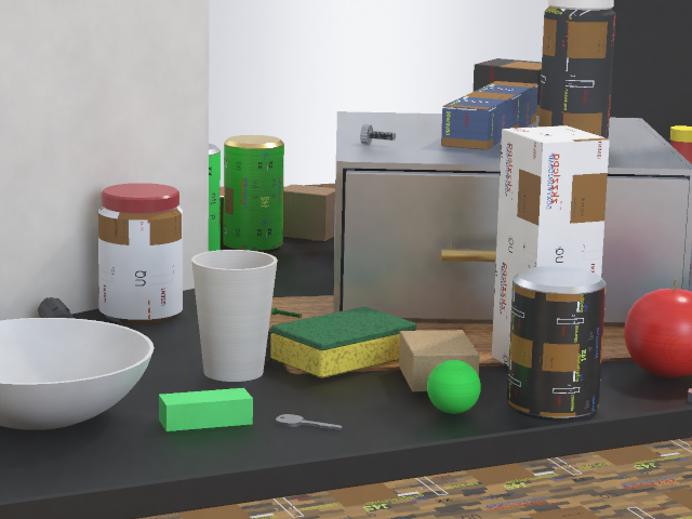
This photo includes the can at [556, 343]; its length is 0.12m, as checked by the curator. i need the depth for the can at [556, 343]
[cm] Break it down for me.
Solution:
Physical span ~ 12.0 cm (from the question)
Opposite edges: (551, 420), (560, 267)
Apparent span = sqrt((560 - 551)**2 + (420 - 267)**2) = 153 px
Focal length ~ 1720 px
Distance = focal length * physical span / apparent span = 1720 * 12.0 / 153 = 134.9 cm
